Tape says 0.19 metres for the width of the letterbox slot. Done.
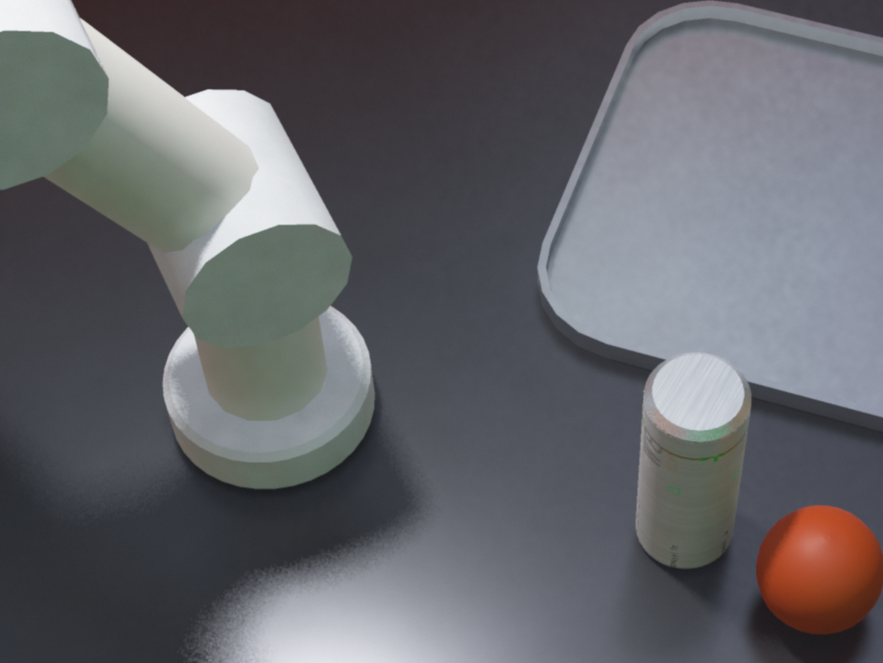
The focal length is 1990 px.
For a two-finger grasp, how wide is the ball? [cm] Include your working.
Distance from the camera ≈ 102.0 cm
Edge pixels: (774, 524), (865, 615)
Span in pixels = √((865 - 774)² + (615 - 524)²) = 129 px
True span = distance from the camera · span in pixels / focal length = 102.0 · 129 / 1990 = 6.6 cm
